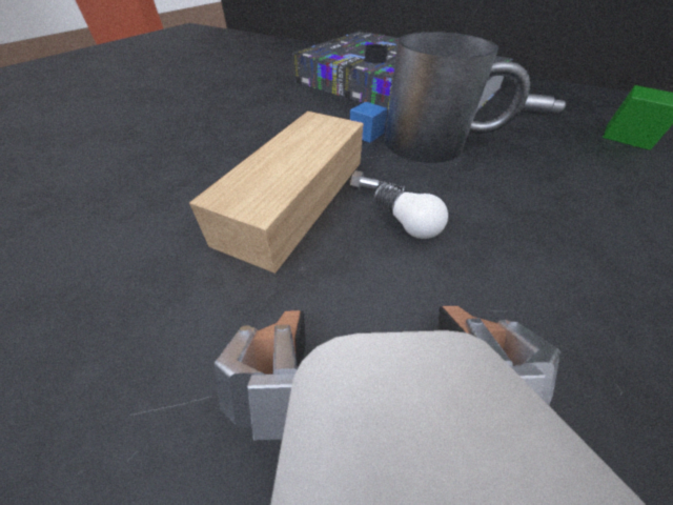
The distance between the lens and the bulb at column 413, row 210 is 7.1 inches.
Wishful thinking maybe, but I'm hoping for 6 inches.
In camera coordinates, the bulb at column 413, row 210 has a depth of 7.1 inches.
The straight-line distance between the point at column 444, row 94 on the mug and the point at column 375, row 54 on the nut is 6.5 inches.
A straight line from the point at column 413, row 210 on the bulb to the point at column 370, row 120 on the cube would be 5.2 inches long.
